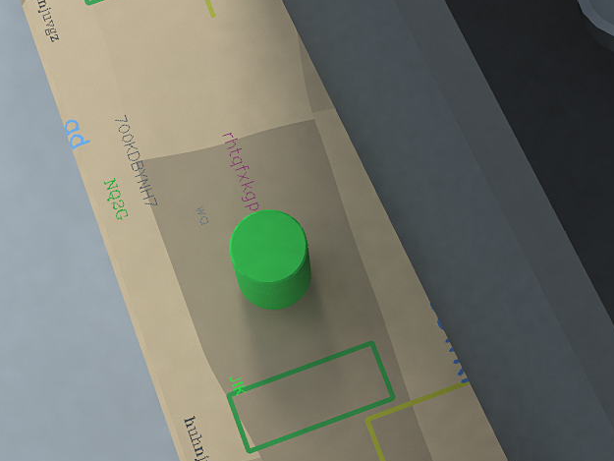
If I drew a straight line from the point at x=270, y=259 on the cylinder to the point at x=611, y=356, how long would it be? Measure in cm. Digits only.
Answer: 17.3
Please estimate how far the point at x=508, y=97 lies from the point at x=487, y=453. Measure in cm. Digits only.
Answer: 12
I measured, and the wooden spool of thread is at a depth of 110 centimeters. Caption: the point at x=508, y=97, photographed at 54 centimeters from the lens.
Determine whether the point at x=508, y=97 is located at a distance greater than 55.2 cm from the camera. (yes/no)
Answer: No.
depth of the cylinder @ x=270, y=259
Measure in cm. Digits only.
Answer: 49.9
